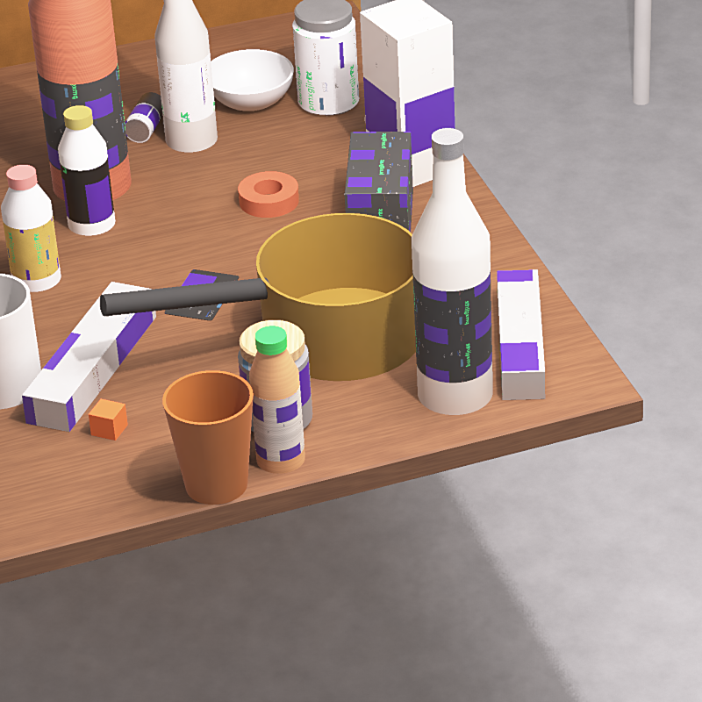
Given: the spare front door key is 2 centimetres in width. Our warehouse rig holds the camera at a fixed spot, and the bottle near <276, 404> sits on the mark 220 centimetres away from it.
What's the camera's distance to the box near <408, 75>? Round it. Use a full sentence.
The distance from the camera to the box near <408, 75> is 254 centimetres.

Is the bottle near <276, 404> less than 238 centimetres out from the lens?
yes

